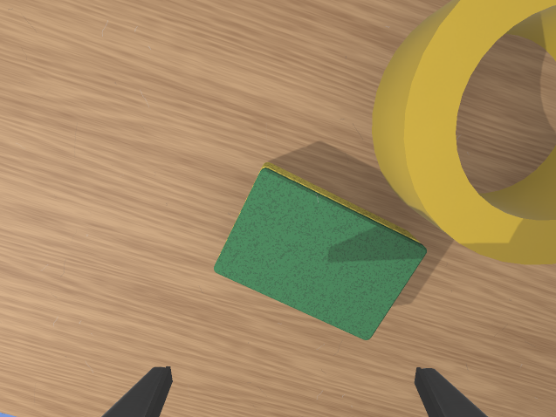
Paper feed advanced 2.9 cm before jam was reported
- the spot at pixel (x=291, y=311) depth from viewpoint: 20 cm.
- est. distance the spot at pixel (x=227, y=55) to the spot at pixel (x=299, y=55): 3.5 cm.
